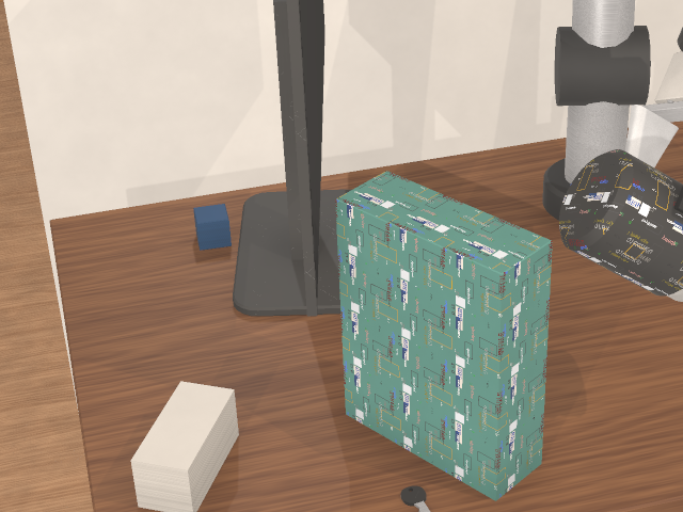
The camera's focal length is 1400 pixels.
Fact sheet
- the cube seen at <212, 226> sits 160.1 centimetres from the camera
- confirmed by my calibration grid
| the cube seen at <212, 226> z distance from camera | 160.1 centimetres |
